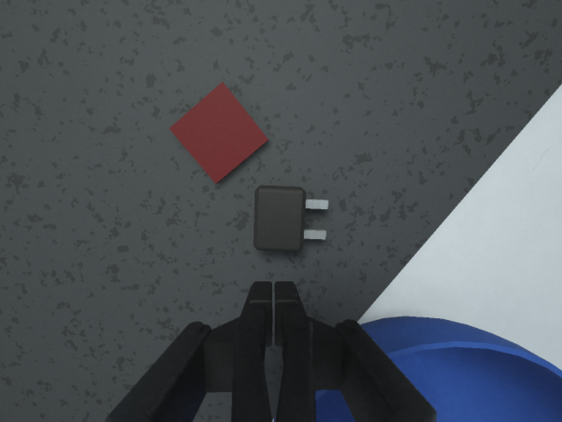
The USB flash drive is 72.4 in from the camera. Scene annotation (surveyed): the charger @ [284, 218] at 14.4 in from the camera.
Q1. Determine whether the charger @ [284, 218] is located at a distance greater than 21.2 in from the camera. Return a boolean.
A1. false

